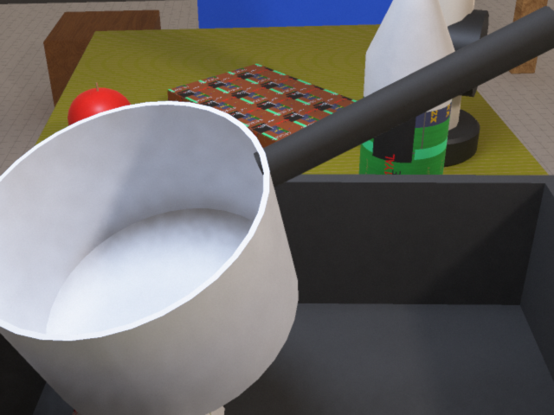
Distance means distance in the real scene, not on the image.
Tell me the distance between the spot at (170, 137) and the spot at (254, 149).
80 mm
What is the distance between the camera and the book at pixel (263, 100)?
964 mm
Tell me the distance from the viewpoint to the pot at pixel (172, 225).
493 mm
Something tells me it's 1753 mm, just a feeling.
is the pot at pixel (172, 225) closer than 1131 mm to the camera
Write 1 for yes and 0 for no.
1
